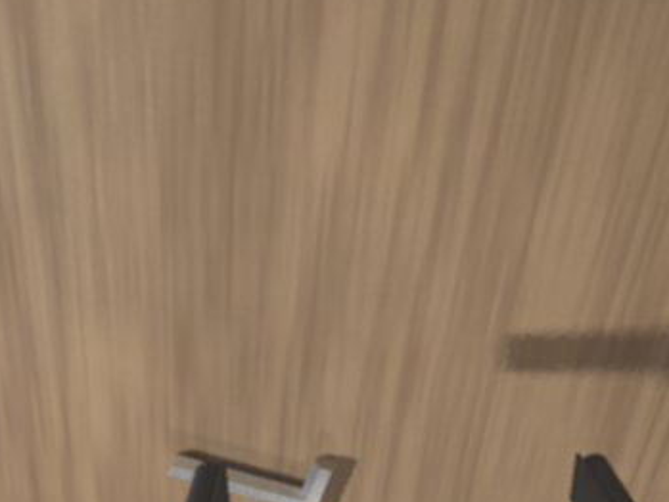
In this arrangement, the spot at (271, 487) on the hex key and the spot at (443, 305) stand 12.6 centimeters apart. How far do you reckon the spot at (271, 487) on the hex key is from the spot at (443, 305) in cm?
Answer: 12.6 centimeters.
